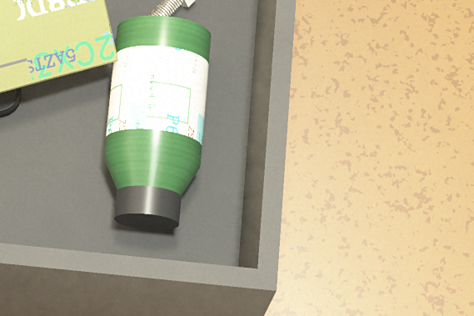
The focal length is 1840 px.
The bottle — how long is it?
9.9 centimetres

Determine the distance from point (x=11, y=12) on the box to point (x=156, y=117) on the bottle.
8.2 centimetres

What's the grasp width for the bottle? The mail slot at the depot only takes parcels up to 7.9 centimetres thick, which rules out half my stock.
4.5 centimetres

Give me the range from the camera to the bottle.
84.1 centimetres

